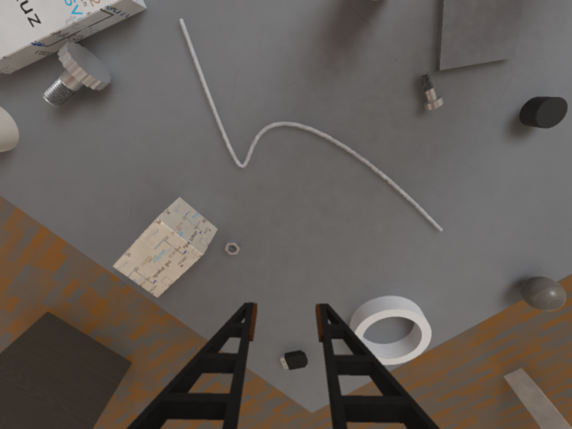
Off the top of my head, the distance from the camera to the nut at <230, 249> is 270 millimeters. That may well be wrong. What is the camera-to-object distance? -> 333 millimeters.
